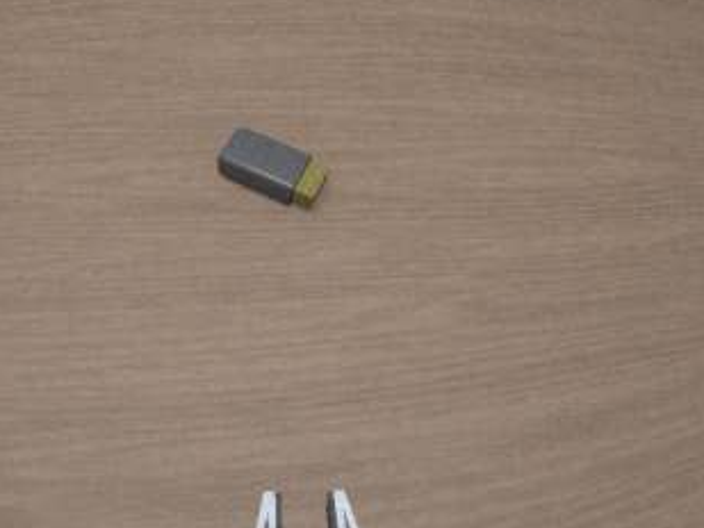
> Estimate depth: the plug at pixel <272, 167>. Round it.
31 cm
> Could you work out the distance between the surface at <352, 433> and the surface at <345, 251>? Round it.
9 cm
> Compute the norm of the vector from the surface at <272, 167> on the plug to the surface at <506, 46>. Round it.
22 cm
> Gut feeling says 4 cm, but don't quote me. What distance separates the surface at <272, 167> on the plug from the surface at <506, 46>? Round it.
22 cm
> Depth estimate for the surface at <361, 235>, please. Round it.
32 cm
